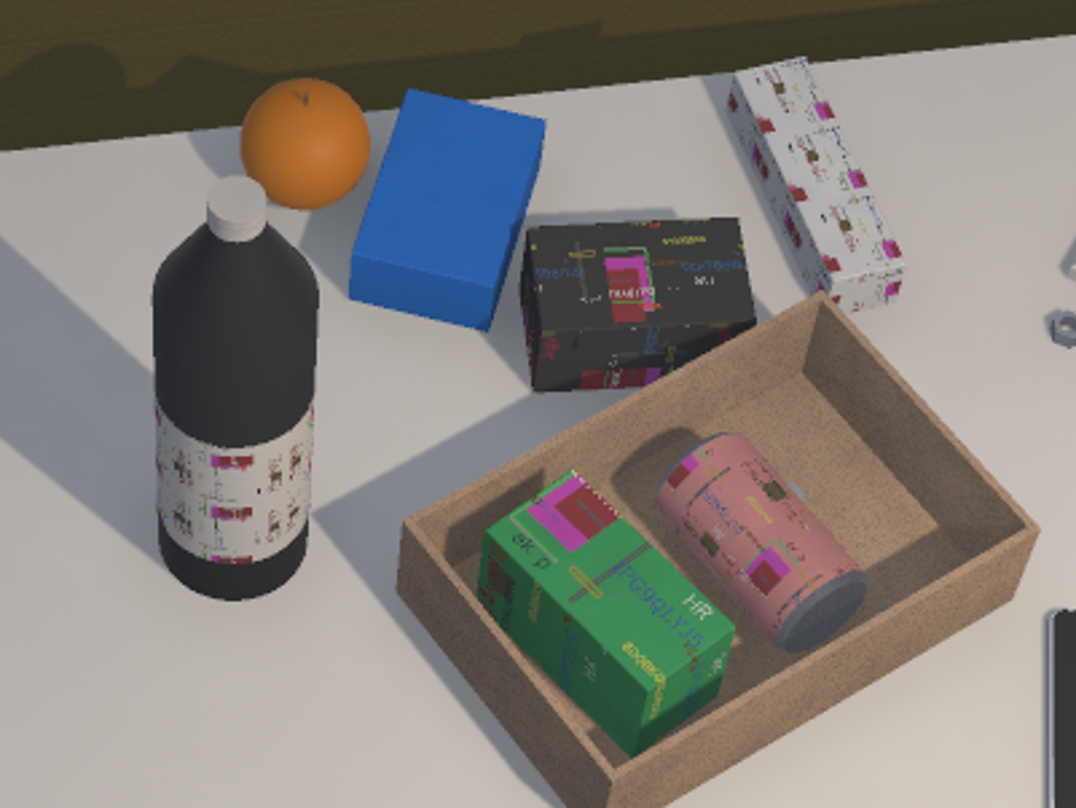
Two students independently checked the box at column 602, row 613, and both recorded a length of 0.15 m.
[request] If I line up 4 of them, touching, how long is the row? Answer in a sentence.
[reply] That comes to 0.6 m.
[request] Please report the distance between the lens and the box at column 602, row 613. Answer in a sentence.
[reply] The camera is separated from the box at column 602, row 613 by 1.78 m.
